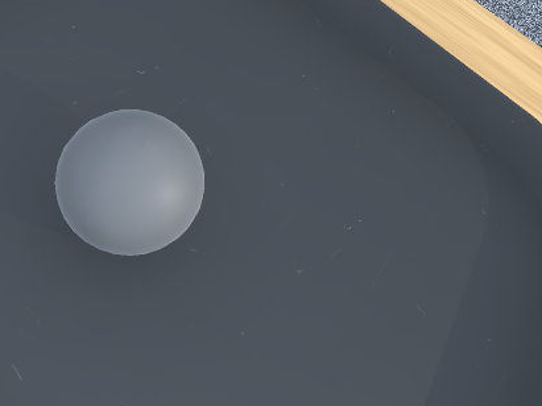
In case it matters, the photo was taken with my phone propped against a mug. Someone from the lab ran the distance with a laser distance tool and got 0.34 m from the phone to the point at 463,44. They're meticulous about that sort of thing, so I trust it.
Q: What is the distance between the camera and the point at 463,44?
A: 0.34 m
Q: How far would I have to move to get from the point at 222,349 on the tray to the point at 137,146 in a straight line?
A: ~0.072 m
